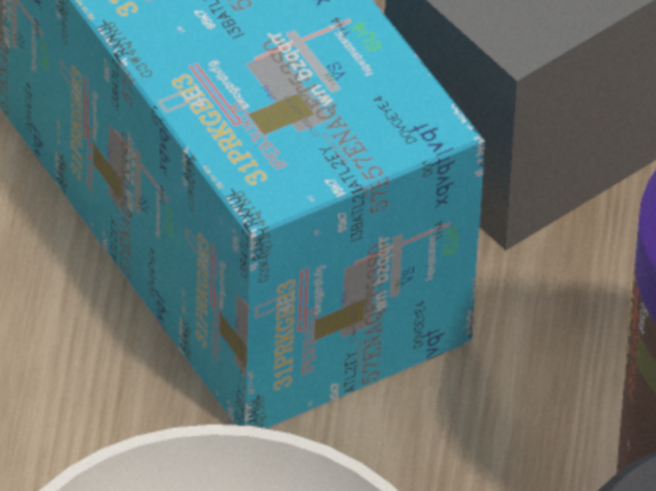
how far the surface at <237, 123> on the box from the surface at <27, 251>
9 centimeters

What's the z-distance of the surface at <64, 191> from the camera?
194 centimeters

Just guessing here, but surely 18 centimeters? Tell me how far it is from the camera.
194 centimeters

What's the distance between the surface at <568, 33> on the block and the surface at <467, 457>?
11 centimeters

